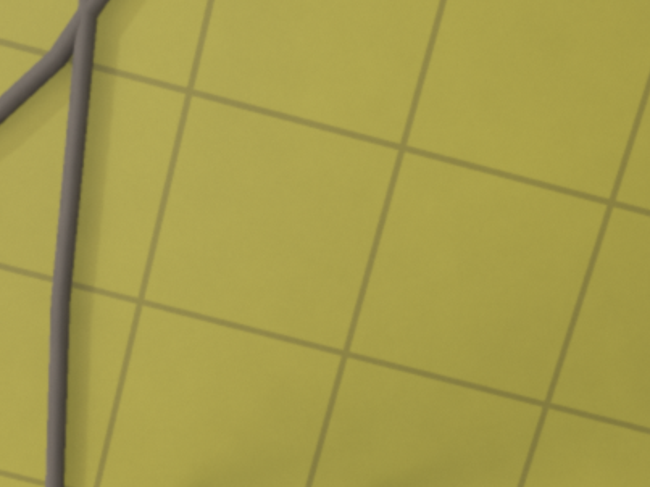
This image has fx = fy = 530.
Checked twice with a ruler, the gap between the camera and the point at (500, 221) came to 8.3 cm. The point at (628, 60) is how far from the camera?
Approx. 8.1 cm.

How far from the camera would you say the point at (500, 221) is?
8.3 cm.

